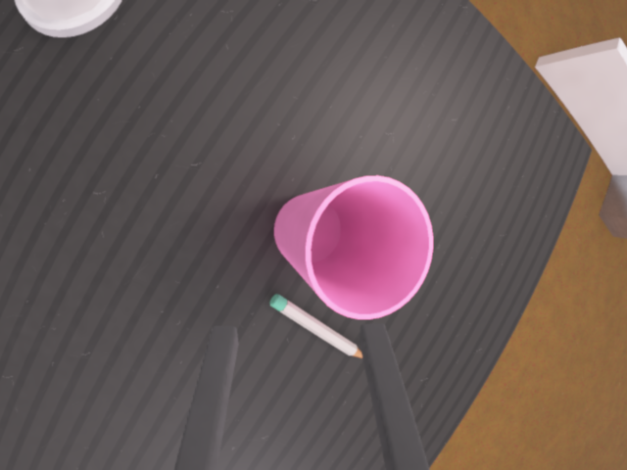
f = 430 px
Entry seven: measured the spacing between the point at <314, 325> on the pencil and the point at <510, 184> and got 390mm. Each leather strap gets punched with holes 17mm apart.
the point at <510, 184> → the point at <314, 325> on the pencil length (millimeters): 390
